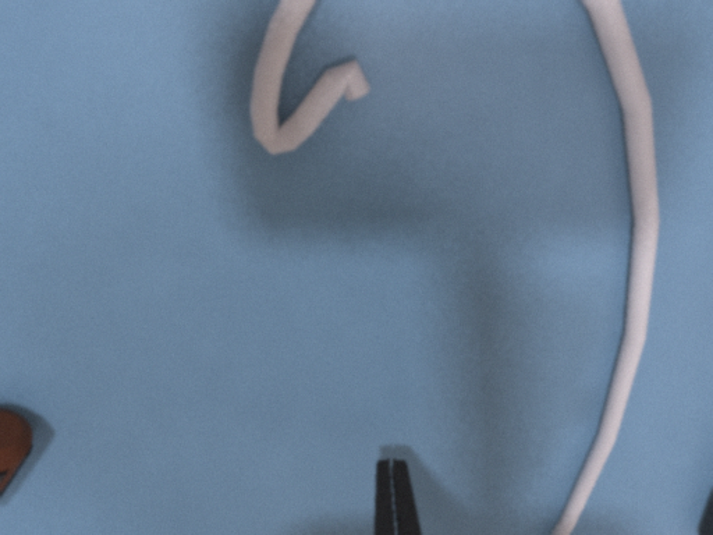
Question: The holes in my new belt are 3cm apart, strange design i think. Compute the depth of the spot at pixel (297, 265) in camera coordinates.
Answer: roughly 10.3cm

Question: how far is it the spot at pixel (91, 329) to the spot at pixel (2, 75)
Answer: roughly 5.2cm

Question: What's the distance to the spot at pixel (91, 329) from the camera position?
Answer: roughly 11.1cm

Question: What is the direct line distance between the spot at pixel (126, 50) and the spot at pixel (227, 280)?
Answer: roughly 4.5cm

